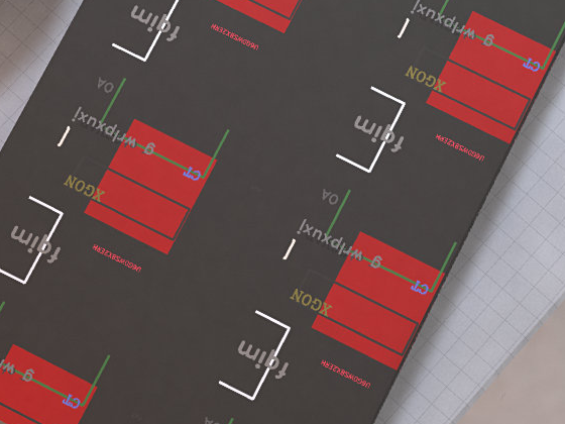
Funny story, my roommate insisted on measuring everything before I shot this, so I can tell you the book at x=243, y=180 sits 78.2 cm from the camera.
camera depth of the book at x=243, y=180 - 78.2 cm.
